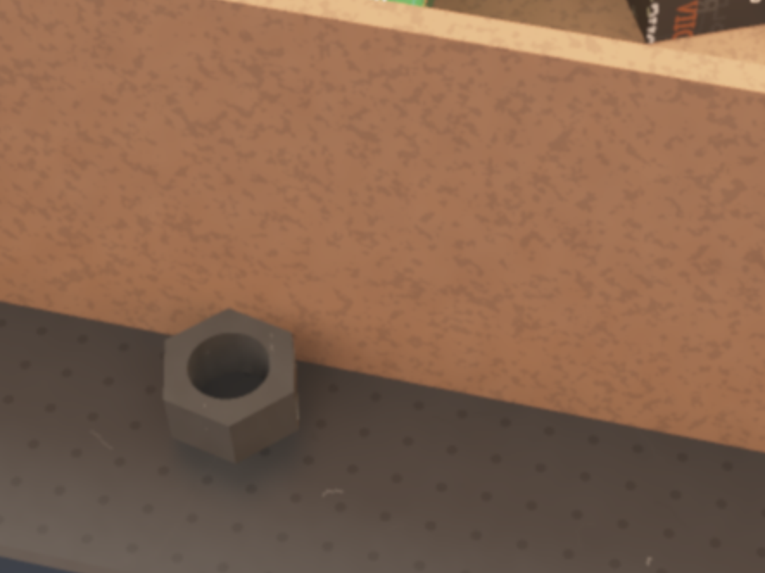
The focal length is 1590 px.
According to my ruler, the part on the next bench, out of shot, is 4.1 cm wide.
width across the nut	3.2 cm
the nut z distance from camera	41 cm
